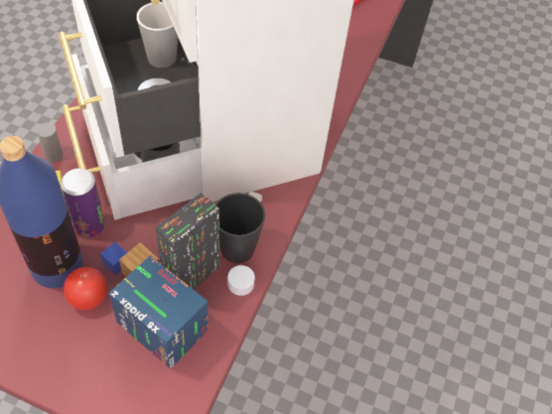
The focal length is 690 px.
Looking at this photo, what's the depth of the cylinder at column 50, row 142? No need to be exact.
roughly 1.23 m
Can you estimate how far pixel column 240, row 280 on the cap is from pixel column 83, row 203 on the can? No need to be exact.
roughly 0.28 m
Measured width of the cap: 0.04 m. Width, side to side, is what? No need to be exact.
0.04 m
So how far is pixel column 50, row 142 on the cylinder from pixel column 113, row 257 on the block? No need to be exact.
roughly 0.26 m
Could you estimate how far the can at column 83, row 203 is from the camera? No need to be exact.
roughly 1.09 m
